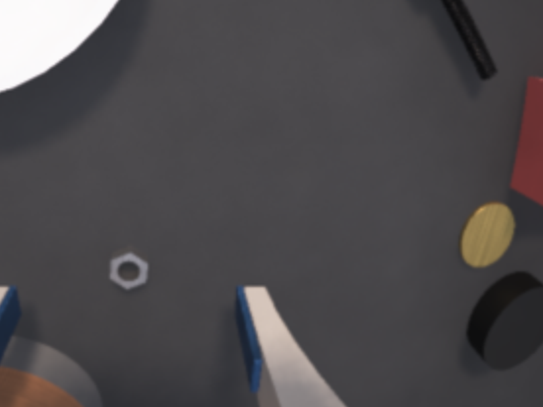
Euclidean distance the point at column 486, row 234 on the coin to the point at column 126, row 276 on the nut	11.4 centimetres
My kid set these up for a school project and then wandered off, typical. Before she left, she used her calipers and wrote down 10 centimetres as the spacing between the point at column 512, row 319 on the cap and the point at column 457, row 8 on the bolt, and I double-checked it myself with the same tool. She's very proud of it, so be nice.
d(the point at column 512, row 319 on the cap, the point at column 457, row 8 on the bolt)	10 centimetres
